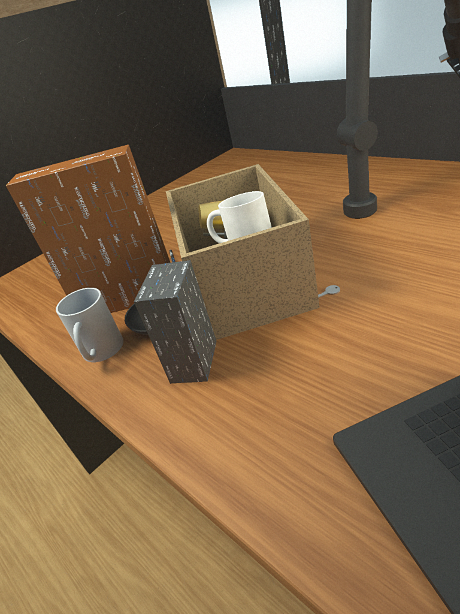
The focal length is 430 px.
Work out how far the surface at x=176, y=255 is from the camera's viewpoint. 1.015 metres
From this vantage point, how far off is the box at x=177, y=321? 0.593 metres
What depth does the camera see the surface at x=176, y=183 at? 1.421 metres
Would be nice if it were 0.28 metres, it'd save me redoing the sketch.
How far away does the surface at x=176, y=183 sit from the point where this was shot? 1.421 metres
